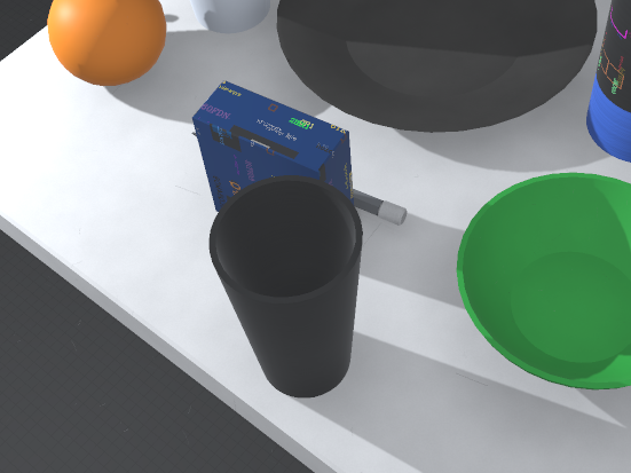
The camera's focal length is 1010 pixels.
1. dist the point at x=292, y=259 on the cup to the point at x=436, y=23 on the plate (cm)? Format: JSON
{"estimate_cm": 23.1}
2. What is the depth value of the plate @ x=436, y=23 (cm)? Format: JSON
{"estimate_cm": 65}
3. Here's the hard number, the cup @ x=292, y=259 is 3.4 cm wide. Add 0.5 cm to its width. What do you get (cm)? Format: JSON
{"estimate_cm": 3.9}
